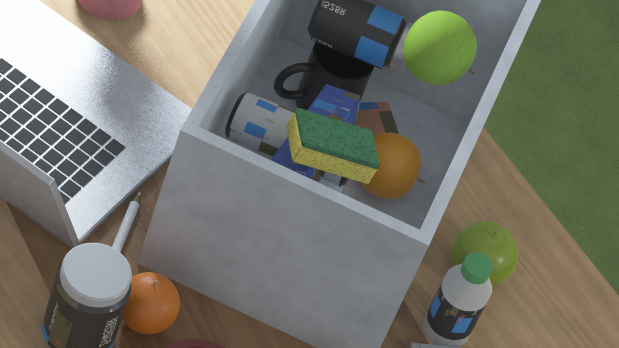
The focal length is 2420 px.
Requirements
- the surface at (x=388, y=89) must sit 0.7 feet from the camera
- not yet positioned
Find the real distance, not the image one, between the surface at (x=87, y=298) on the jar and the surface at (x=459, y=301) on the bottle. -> 1.3 feet
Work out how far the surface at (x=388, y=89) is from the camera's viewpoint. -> 8.8 feet
